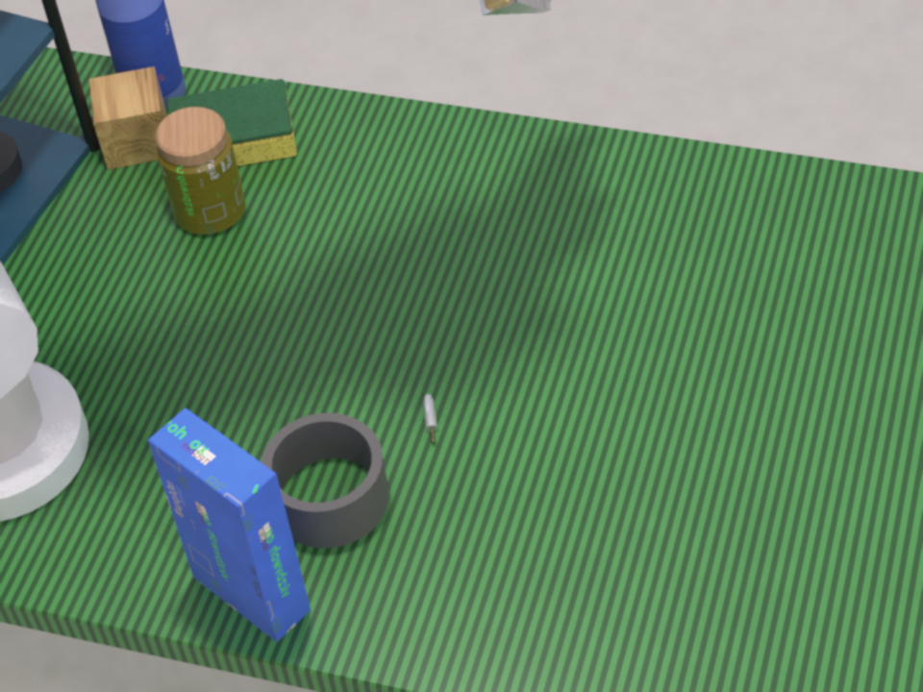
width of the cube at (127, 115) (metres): 0.06
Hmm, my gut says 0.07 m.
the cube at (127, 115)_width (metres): 0.06
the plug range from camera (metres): 1.57
